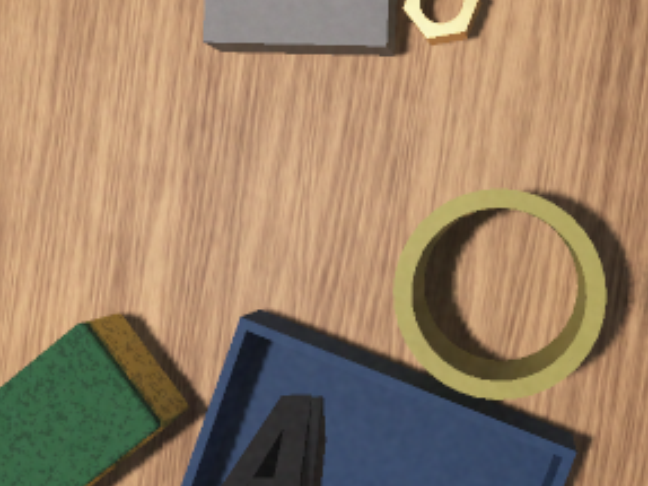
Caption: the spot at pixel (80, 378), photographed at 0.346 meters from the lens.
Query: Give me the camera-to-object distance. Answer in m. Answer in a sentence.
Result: I'll go with the given 0.346 meters.
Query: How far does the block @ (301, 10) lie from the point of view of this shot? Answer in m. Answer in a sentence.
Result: It's 0.33 meters away.
